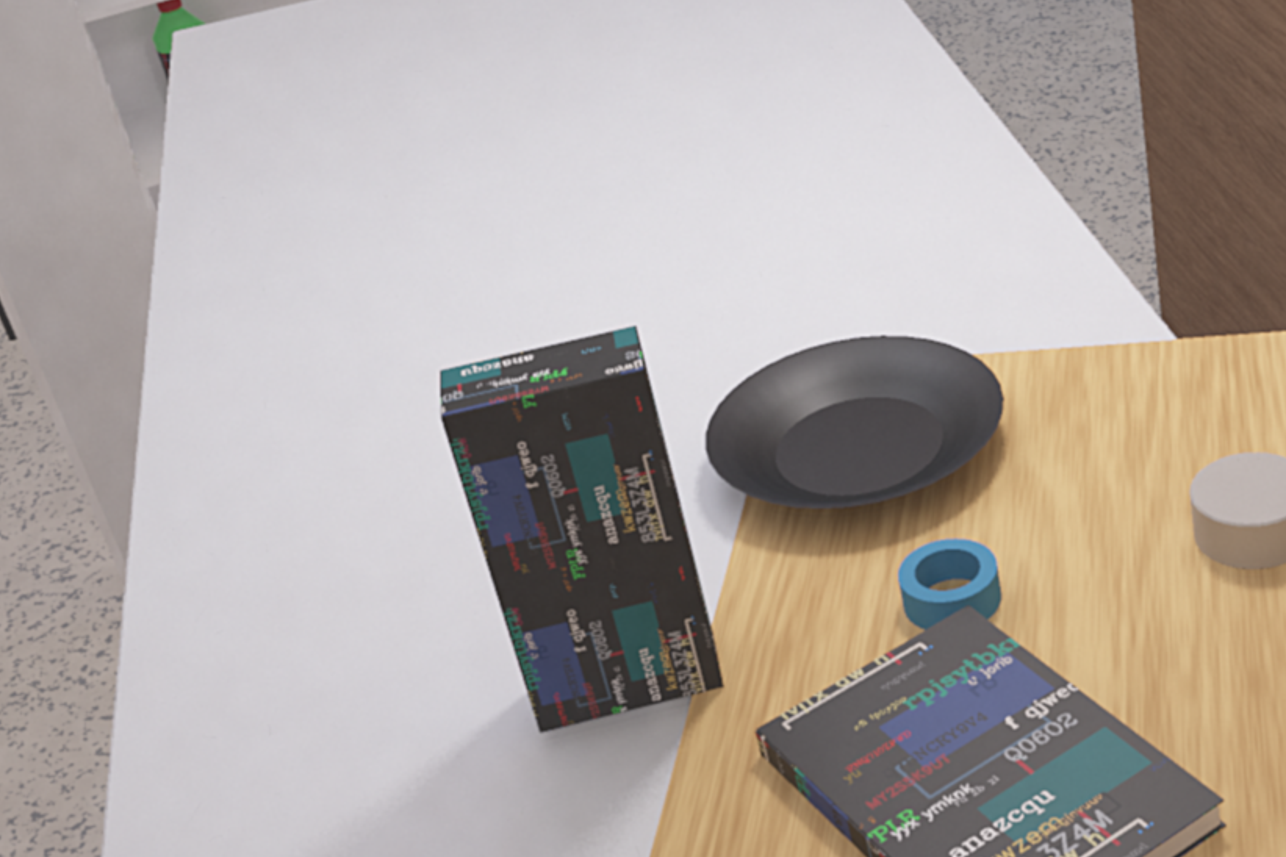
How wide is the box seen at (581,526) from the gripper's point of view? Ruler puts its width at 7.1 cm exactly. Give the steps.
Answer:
Physical span = 7.1 cm (as stated)
Answer: 7.1 cm
